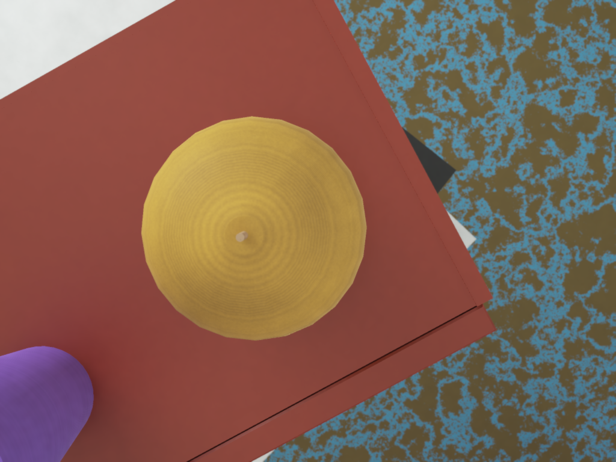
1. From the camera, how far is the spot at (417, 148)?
Somewhere near 0.845 m.
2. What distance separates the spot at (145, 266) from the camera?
It's 0.25 m away.
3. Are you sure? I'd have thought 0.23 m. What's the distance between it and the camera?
Estimated at 0.25 m.
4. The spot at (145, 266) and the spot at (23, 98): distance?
Straight line: 0.093 m.
